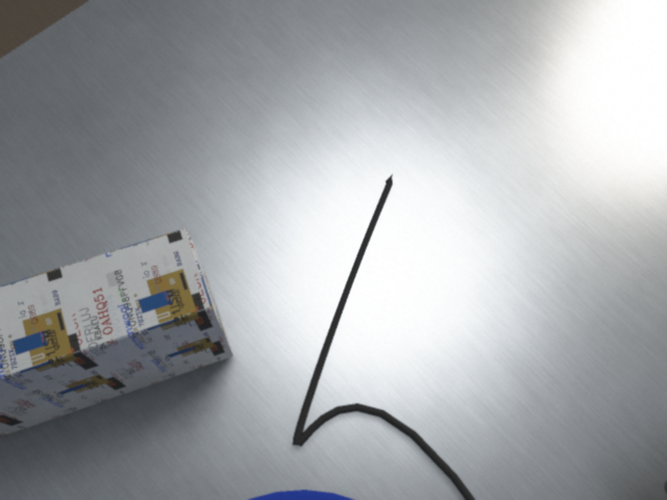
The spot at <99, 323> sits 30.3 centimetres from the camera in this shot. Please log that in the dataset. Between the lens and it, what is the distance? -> The answer is 30.3 centimetres.
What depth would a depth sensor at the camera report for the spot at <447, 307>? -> Depth: 41.2 centimetres.
